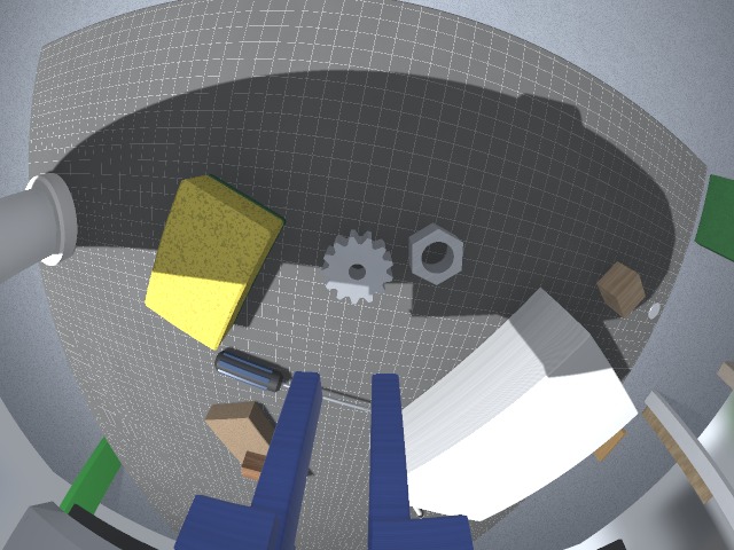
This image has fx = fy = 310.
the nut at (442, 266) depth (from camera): 8 inches
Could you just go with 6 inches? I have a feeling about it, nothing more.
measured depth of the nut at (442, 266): 8 inches
